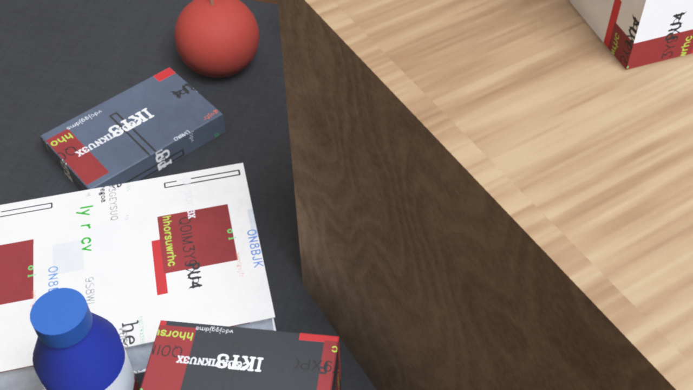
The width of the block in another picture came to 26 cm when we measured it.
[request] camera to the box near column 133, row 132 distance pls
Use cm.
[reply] 71.4
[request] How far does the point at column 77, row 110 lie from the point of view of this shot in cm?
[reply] 76.4
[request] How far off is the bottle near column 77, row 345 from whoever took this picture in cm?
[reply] 47.9
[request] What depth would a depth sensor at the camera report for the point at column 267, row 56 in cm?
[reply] 80.7
